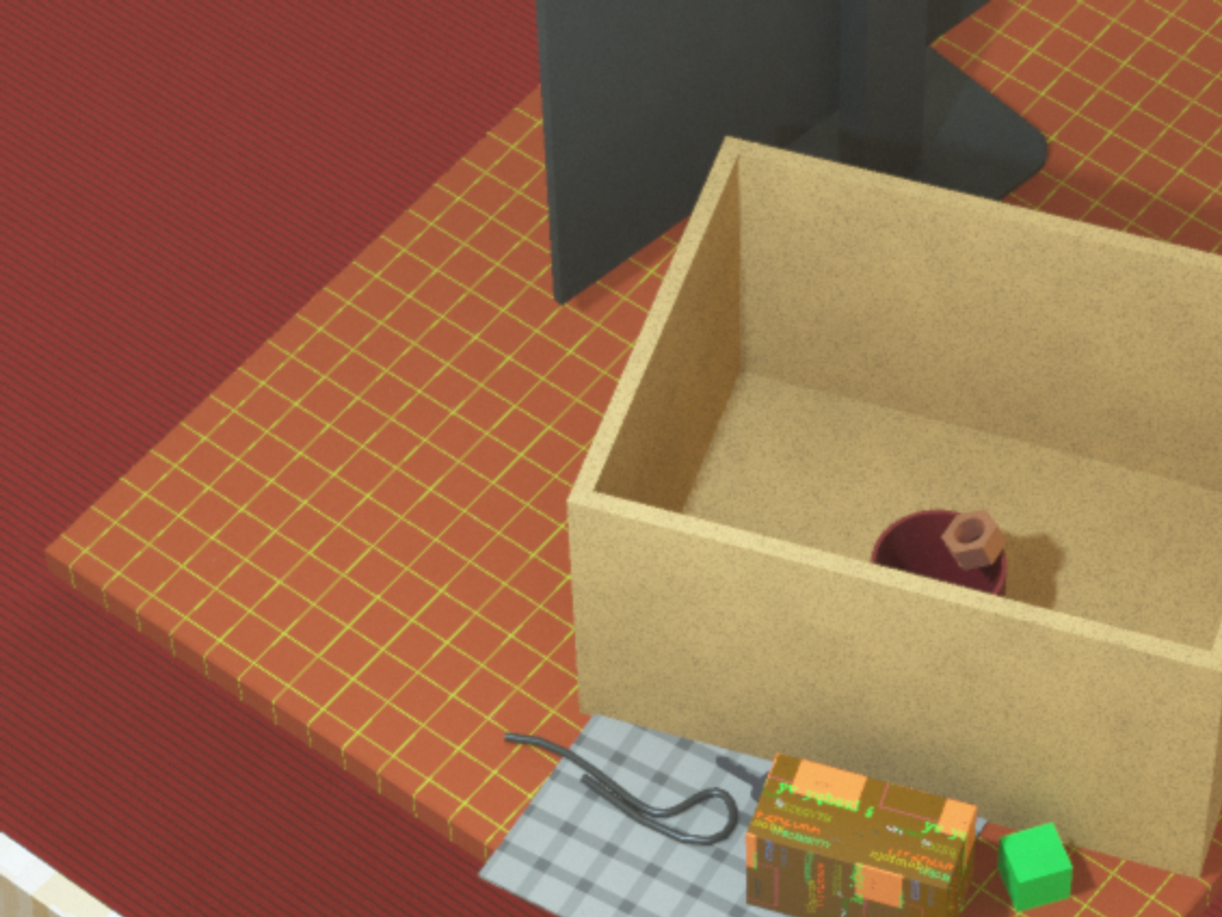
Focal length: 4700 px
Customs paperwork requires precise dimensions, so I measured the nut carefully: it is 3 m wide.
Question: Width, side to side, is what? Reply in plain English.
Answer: It looks closer to 3 cm, so I'd double-check that 3 m.

